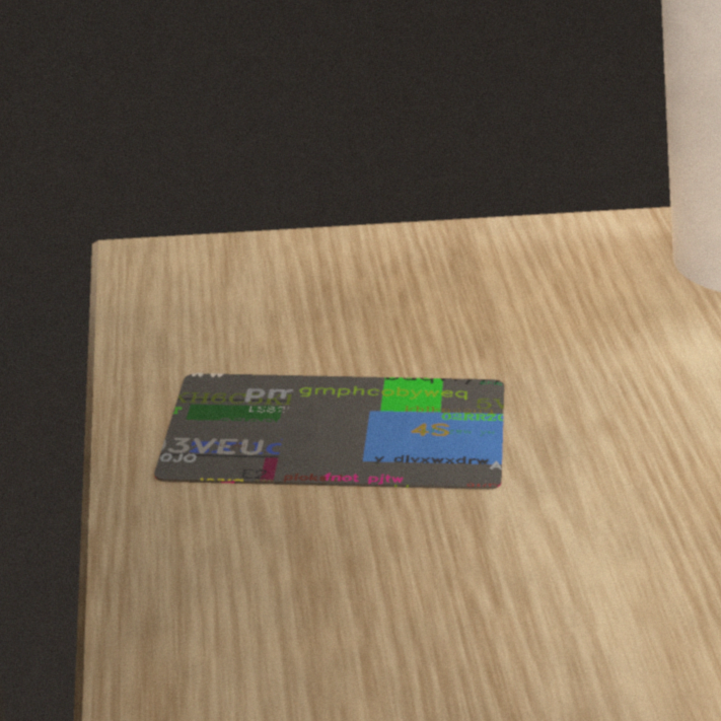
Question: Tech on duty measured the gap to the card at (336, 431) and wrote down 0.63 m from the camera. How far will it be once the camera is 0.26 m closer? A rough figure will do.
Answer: 0.37 m

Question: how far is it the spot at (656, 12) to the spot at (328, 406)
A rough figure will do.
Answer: 3.23 m

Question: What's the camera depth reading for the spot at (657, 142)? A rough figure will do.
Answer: 3.2 m

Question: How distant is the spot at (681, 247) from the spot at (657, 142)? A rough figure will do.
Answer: 2.53 m

